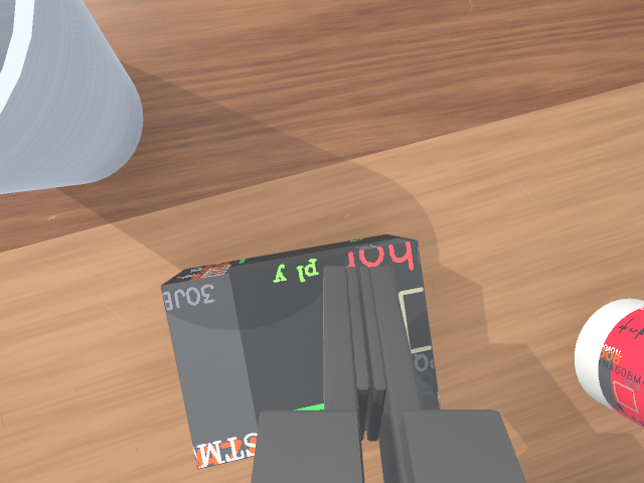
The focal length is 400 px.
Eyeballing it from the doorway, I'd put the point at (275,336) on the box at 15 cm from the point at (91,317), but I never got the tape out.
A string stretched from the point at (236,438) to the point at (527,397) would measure 14.6 cm.
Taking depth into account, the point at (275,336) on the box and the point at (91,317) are 8.8 cm apart.
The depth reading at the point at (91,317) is 17.2 cm.
